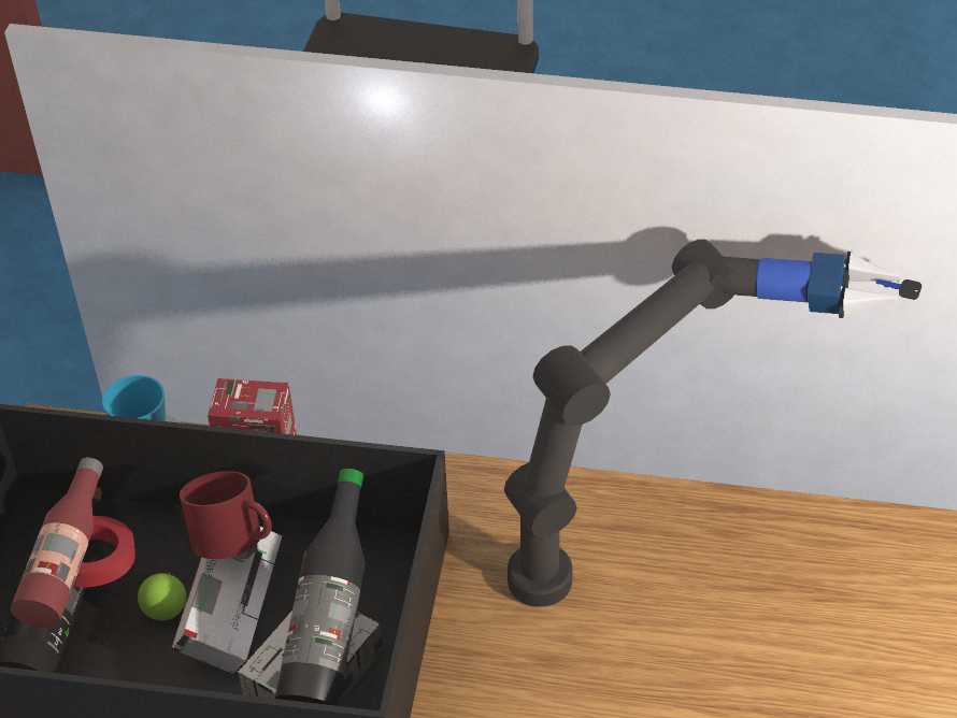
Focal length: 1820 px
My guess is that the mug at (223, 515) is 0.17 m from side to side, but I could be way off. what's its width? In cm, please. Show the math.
Depth ≈ 225.2 cm
Edge pixels: (187, 523), (260, 505)
Size in pixels = √((260 - 187)² + (523 - 505)²) = 75 px
Actual size = depth · size in pixels / focal length = 225.2 · 75 / 1820 = 9.3 cm
